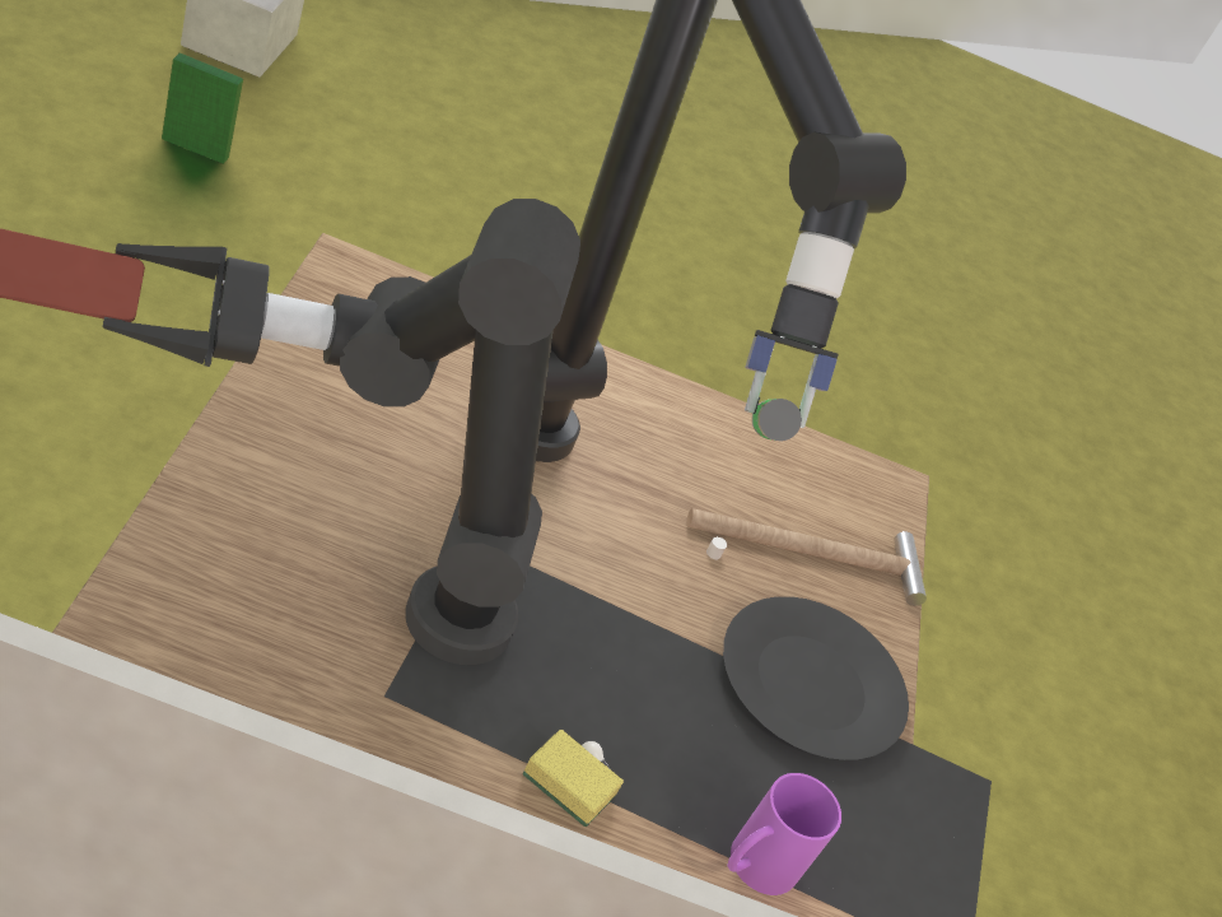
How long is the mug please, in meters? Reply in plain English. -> Approximately 0.13m.
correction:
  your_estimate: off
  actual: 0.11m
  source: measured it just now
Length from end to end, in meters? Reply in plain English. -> It's 0.11m long.
